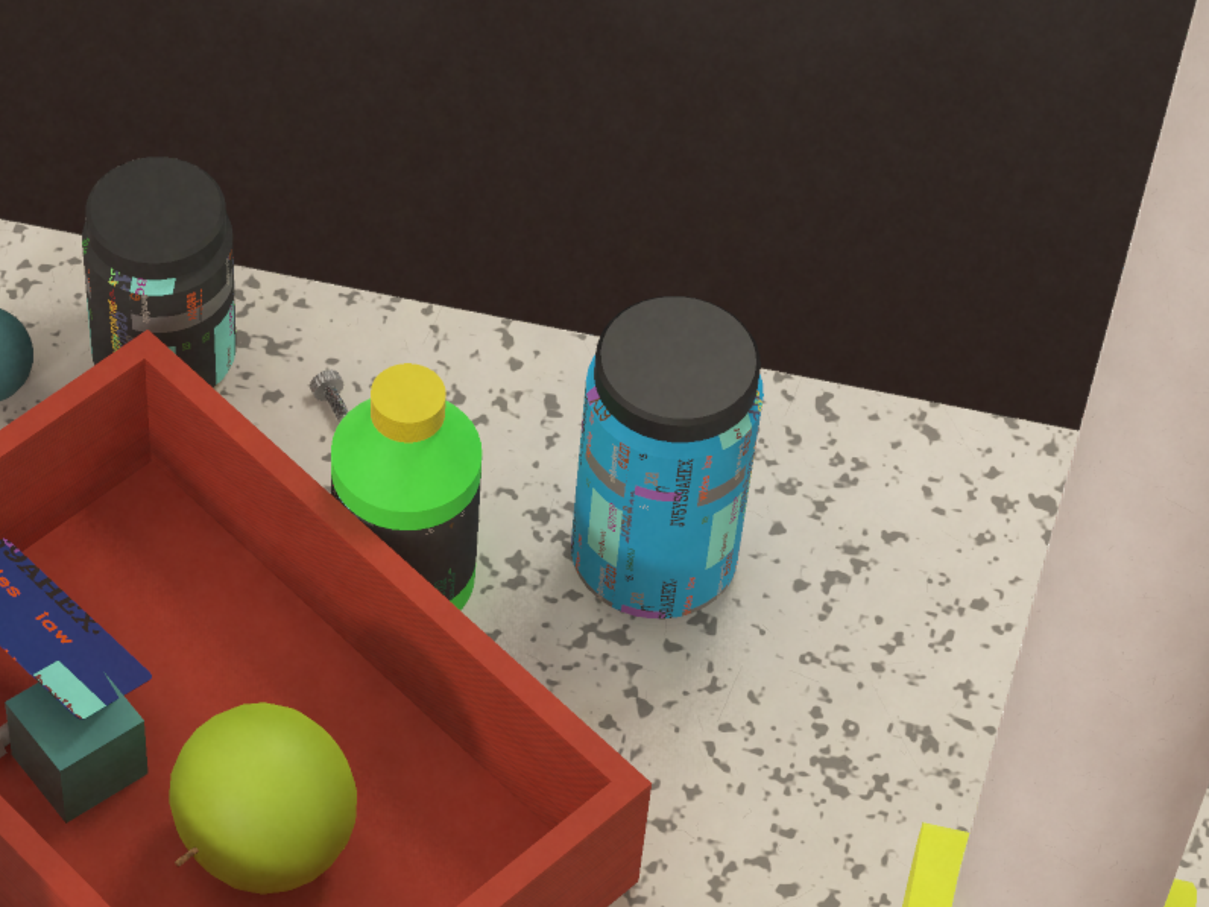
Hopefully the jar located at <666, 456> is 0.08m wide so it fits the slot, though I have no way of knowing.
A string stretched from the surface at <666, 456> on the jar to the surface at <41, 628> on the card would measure 0.26m.
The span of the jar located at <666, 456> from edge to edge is 0.07m.
